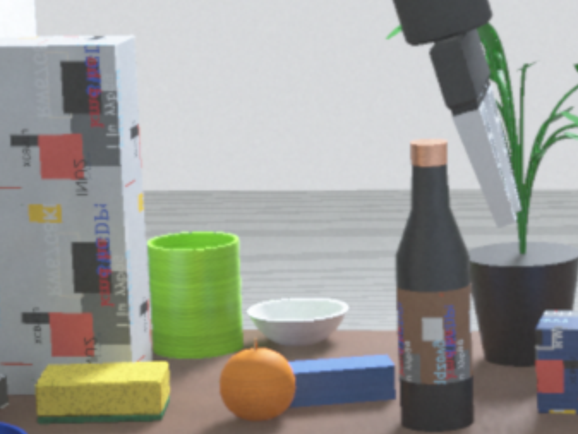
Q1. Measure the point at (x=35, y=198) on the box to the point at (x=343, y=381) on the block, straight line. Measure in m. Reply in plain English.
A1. approx 0.31m

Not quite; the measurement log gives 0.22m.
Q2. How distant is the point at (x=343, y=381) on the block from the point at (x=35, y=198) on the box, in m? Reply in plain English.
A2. I get 0.22m.

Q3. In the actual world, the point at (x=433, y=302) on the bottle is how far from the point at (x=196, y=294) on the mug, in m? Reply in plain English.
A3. 0.25m

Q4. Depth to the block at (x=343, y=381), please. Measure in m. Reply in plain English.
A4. Depth: 1.63m.

